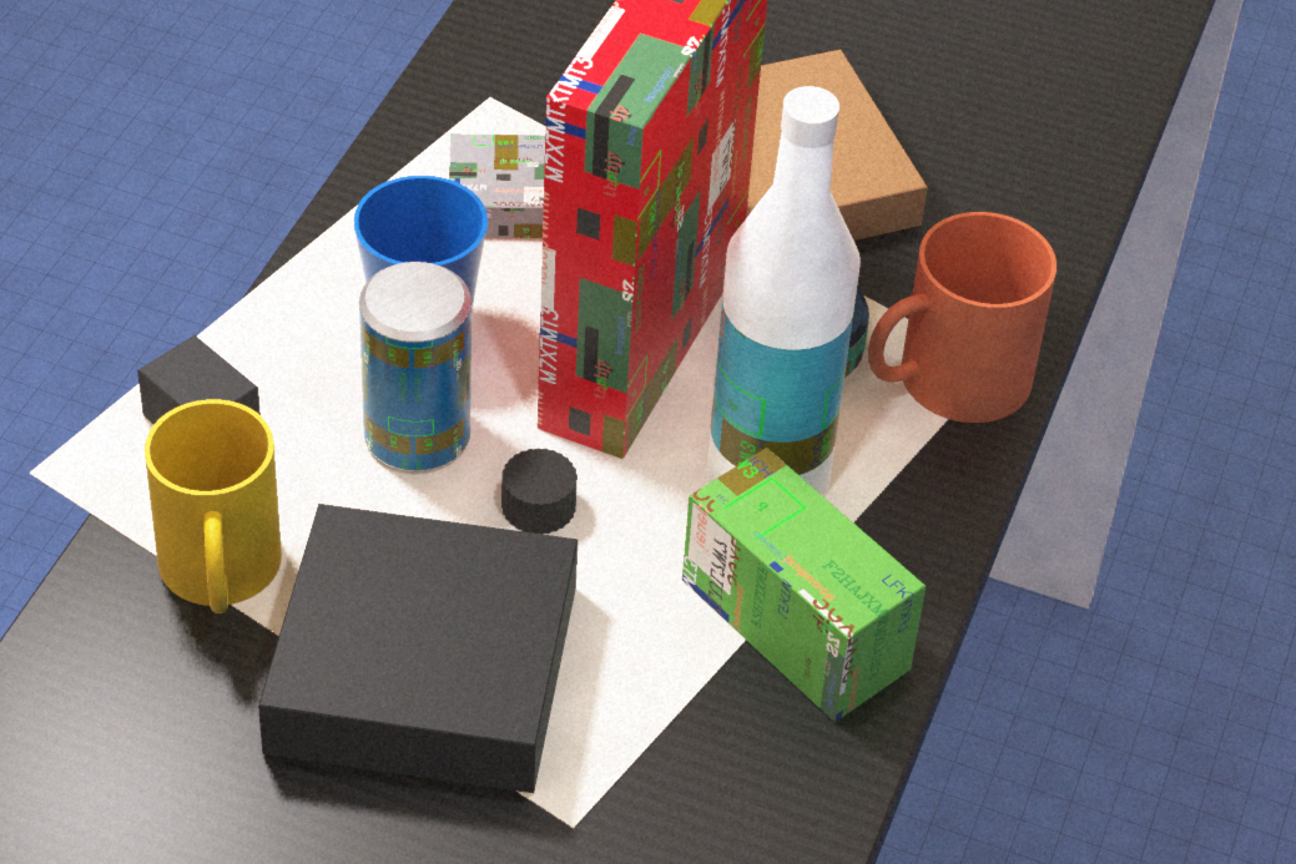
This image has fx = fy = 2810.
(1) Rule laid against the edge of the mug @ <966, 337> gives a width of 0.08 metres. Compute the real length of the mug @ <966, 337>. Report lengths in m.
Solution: ~0.12 metres
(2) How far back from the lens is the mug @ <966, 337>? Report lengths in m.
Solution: ~1.55 metres
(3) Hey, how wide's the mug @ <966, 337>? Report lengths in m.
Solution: 0.08 metres
